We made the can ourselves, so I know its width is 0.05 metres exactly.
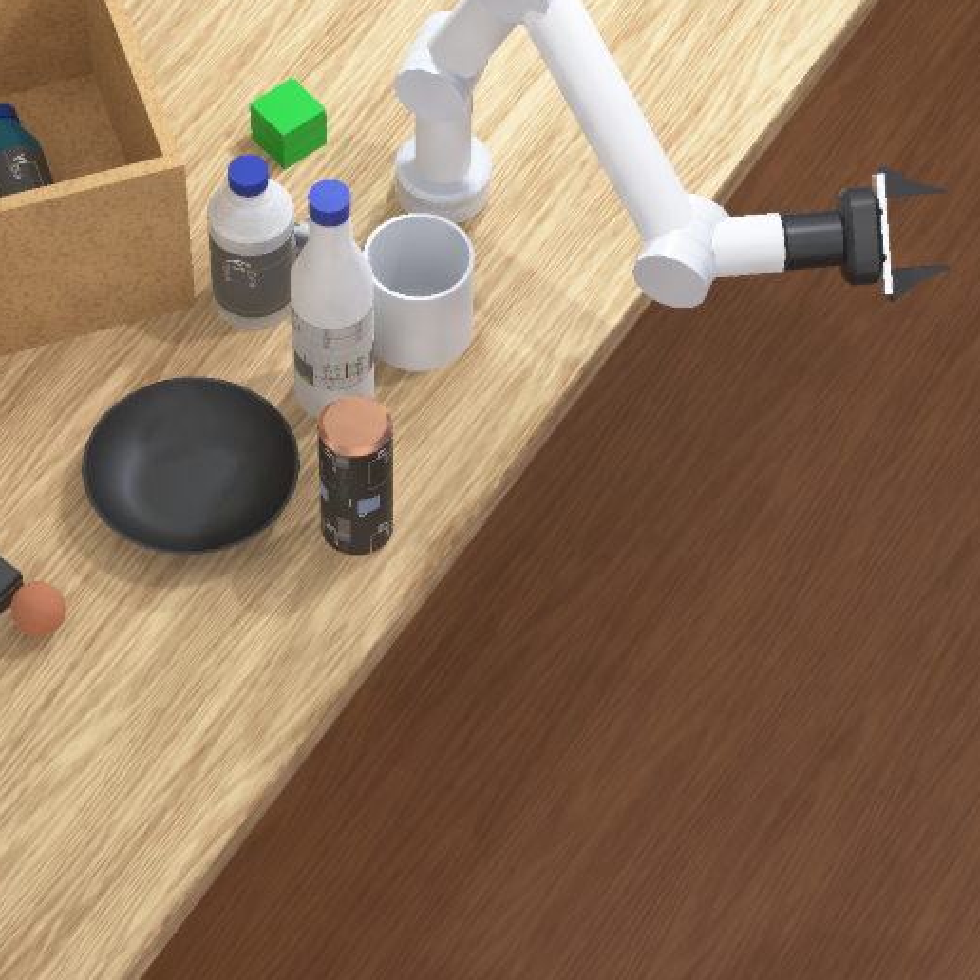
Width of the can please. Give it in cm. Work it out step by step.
True size ≈ 5.0 cm (from the question)
So the width is 5.0 cm.
